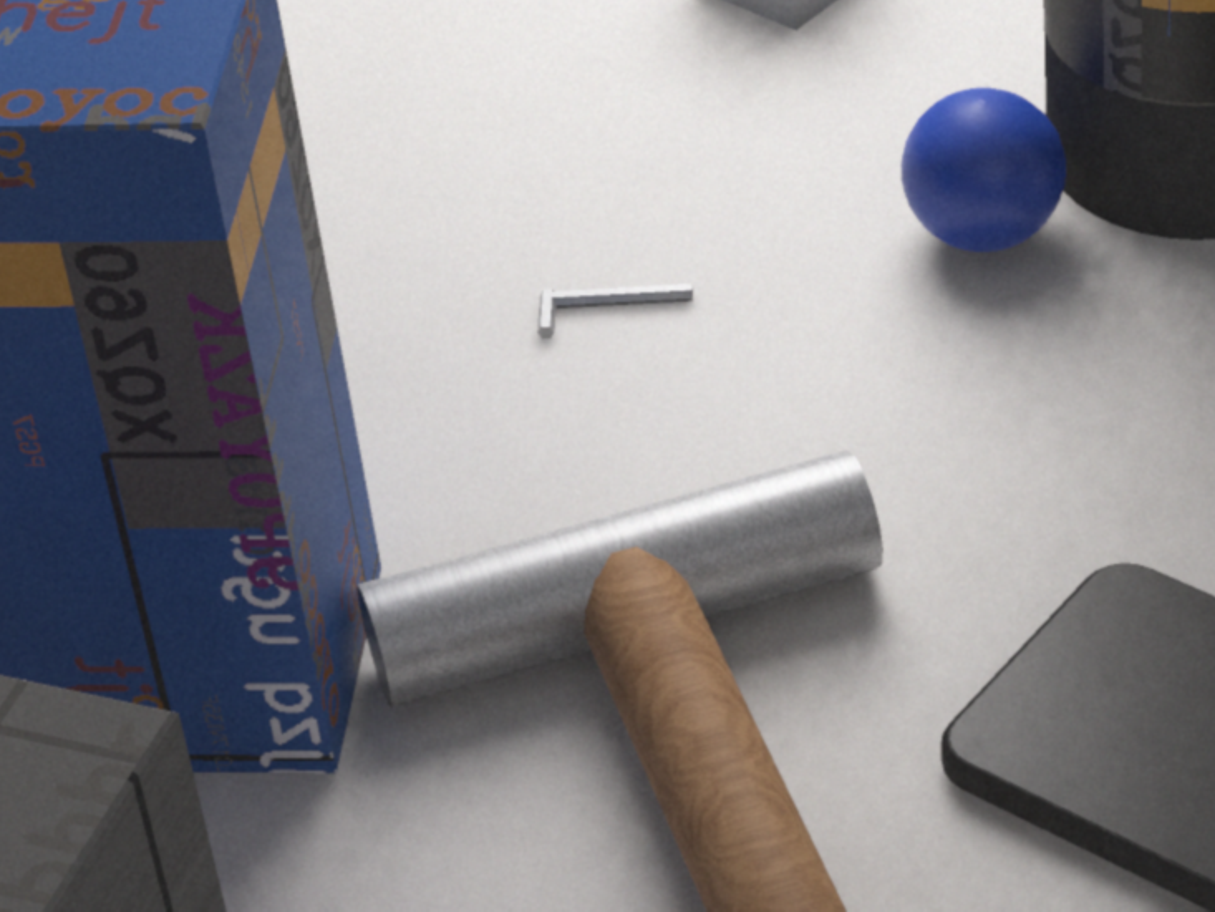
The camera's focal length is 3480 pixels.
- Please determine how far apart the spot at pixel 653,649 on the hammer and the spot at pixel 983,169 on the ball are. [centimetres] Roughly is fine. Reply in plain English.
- About 17 centimeters apart.
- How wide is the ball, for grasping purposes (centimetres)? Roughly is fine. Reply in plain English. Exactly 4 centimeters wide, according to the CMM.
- 4 centimeters
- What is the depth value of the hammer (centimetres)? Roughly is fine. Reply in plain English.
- The camera is 73 centimeters from the hammer.
